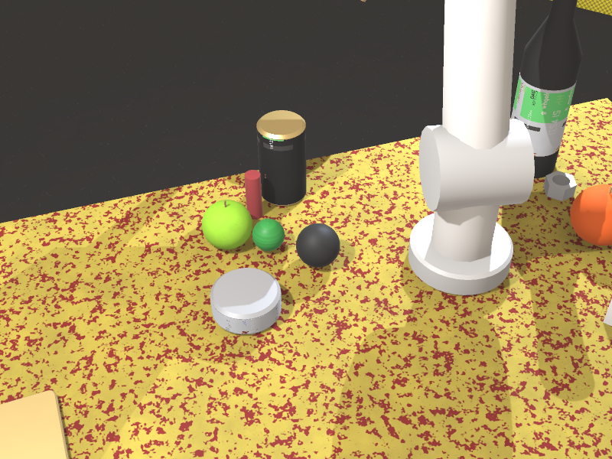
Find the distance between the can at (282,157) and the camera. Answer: 1074 mm
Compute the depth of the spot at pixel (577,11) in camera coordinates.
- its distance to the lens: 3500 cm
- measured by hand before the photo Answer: Roughly 3533 mm. The 3500 cm figure must have the wrong number or unit.
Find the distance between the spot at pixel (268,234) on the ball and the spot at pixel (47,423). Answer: 353 mm
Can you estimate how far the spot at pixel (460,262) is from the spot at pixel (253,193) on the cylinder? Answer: 289 mm
